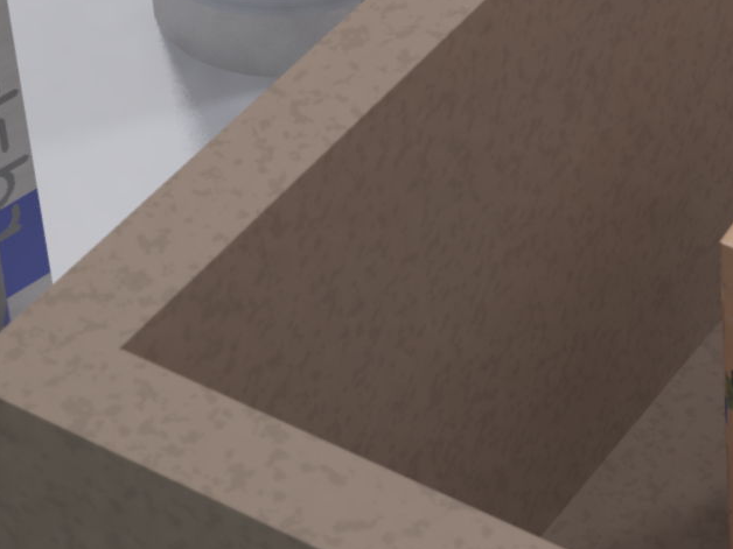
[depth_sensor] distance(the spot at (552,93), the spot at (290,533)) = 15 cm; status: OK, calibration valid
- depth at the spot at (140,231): 43 cm
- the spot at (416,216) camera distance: 47 cm
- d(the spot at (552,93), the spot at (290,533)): 15 cm
